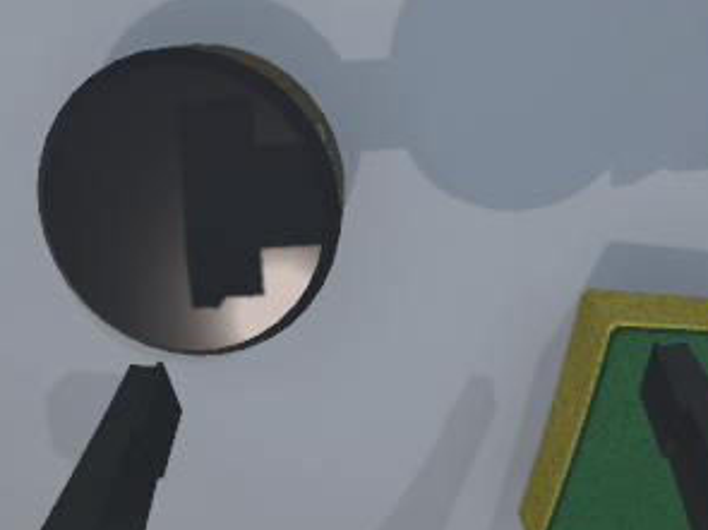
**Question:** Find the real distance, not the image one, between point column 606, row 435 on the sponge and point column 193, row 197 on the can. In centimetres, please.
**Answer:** 13.8

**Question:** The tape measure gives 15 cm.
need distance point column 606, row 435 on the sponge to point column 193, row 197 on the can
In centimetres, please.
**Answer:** 15

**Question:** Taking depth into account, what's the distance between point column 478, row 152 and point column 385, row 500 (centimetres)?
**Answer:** 14.7

